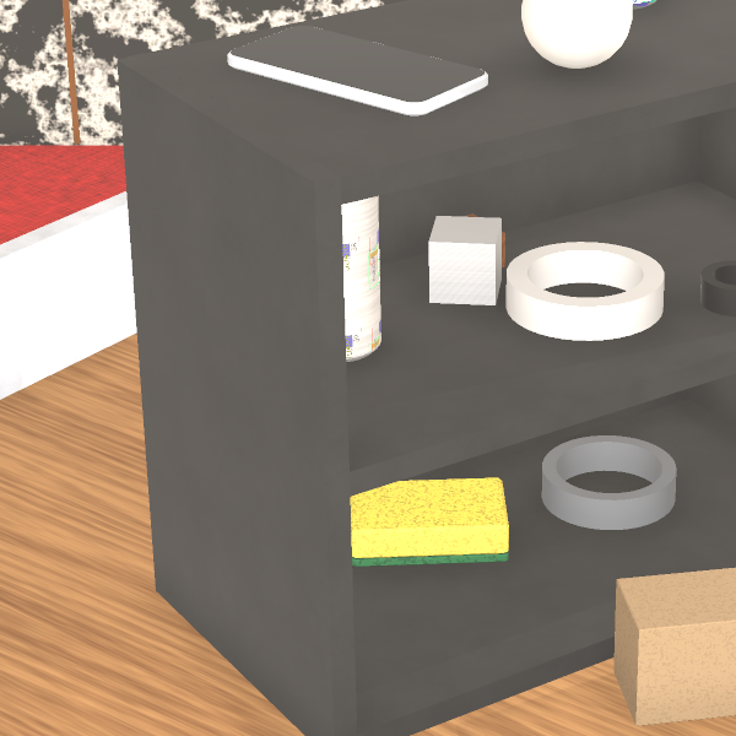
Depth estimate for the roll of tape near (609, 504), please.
That's 1.64 meters.

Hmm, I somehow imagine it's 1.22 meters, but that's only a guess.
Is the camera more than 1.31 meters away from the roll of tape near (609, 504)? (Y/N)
Y.

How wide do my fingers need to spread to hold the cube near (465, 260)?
Close to 0.05 meters.

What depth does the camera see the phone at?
1.4 meters from the camera.

